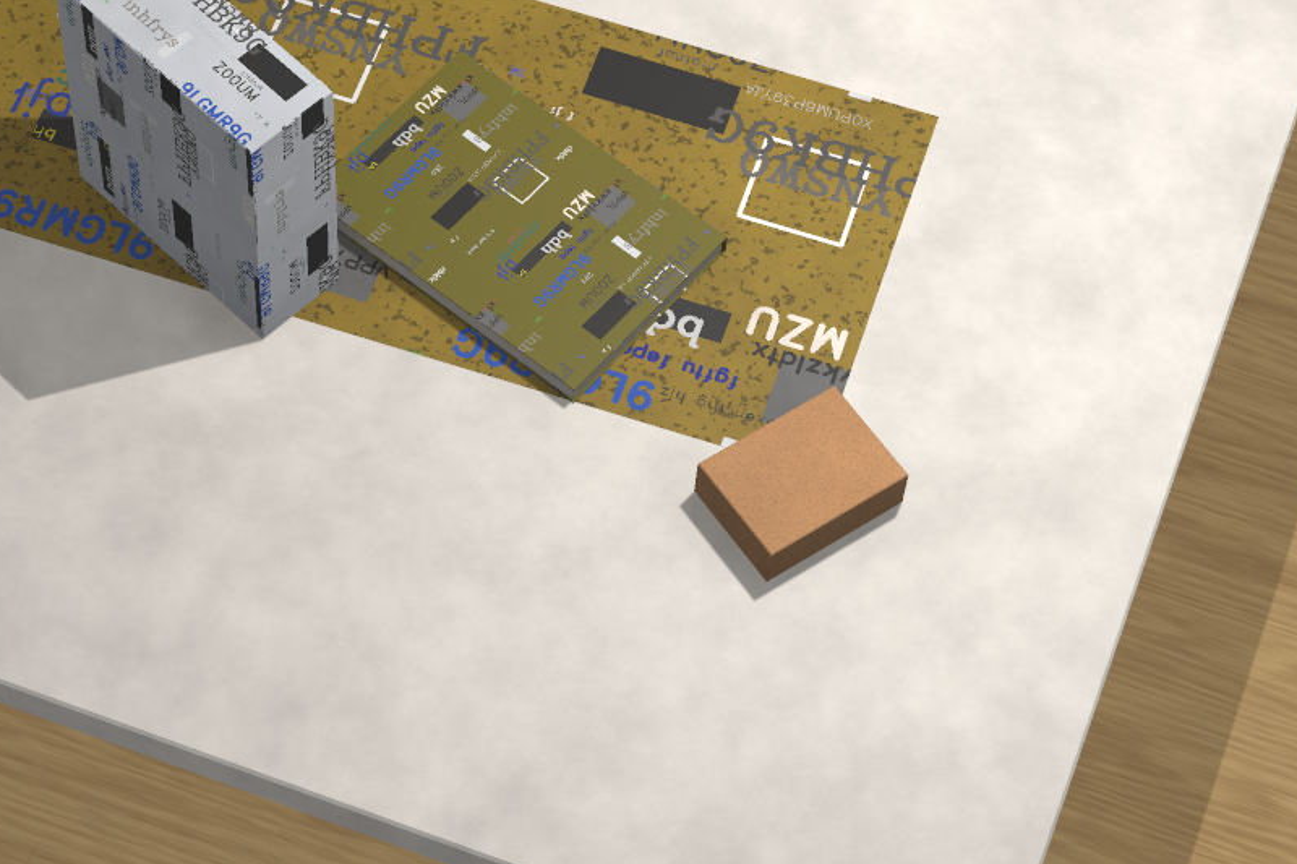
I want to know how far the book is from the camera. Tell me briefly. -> I'd say 7.2 ft.
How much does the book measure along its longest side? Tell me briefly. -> 0.7 ft.
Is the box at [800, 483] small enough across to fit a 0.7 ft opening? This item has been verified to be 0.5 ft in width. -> Yes
